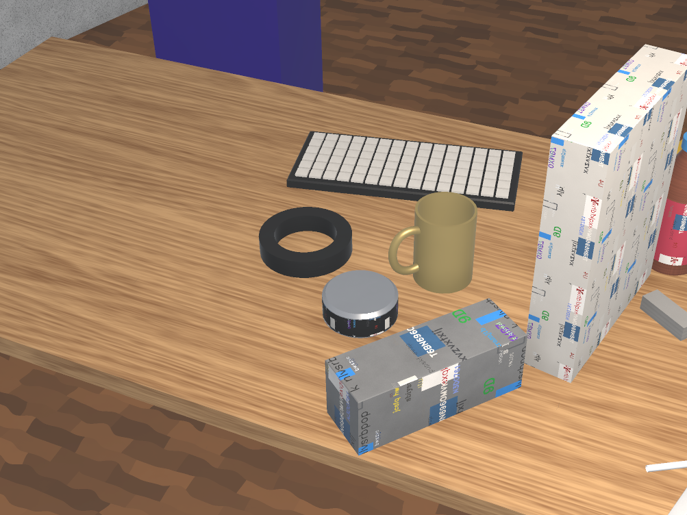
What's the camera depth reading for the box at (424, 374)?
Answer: 95.7 cm
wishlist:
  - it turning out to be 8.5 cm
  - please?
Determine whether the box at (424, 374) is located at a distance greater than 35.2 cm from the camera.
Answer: yes
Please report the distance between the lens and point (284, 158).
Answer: 140.8 cm
